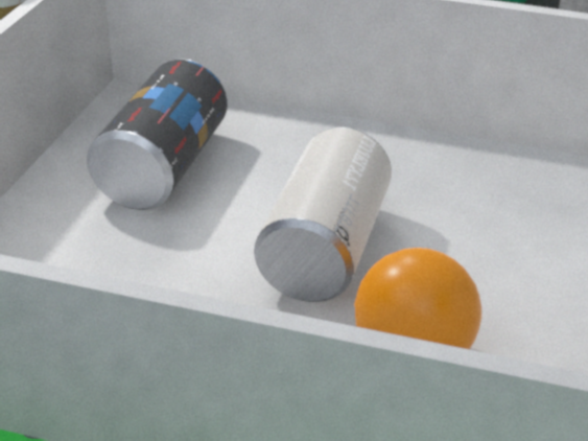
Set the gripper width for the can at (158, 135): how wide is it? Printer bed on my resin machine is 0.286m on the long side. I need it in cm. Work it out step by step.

Depth: about 74.0 cm
Edge pixels: (126, 104), (192, 163)
Size in the image = sqrt((192 - 126)^2 + (163 - 104)^2) = 89 px
Focal length: about 1020 px
Actual size = depth * size in the image / focal length = 74.0 * 89 / 1020 = 6.5 cm
